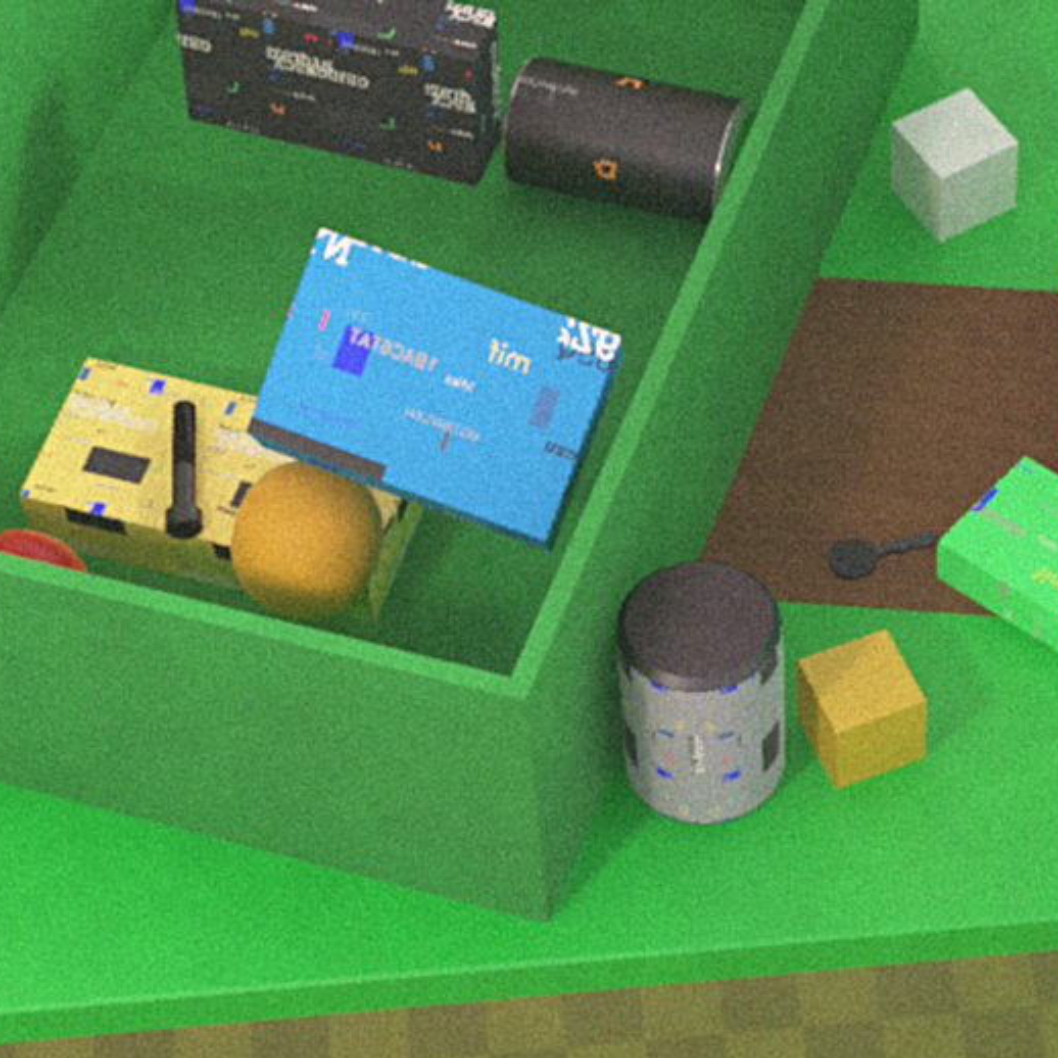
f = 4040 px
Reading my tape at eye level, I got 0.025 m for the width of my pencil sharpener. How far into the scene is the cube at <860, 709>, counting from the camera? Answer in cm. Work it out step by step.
Physical size ≈ 5.5 cm
Endpoints: (805, 728), (917, 688)
Apparent size = √((917 - 805)² + (728 - 688)²) = 119 px
Distance from the camera = focal length · physical size / apparent size = 4040 · 5.5 / 119 = 186.7 cm
